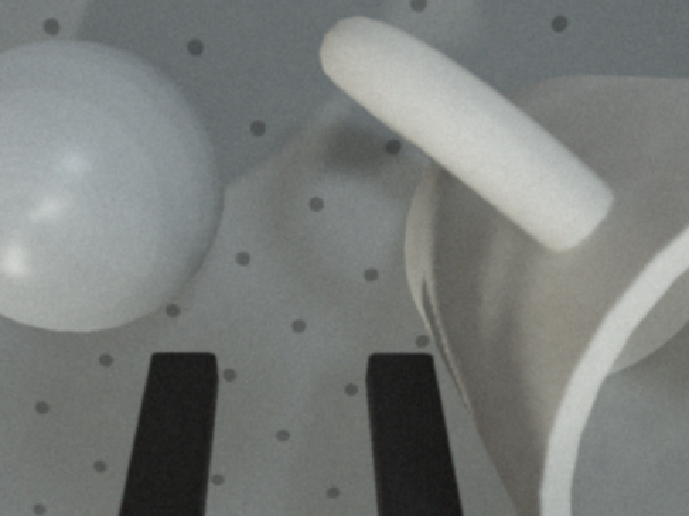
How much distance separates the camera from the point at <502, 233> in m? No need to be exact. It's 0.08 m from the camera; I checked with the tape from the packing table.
0.08
